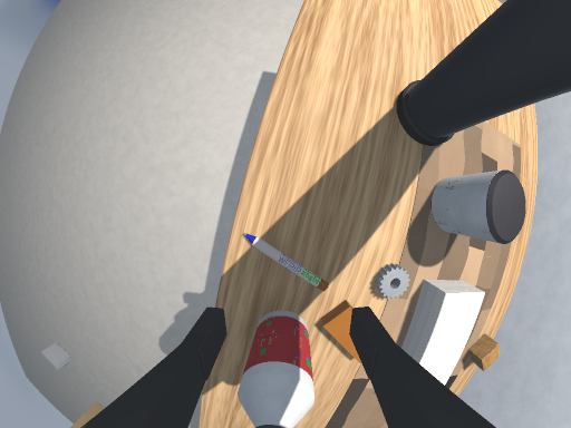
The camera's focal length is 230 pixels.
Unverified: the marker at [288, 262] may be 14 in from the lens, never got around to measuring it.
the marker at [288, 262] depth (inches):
10
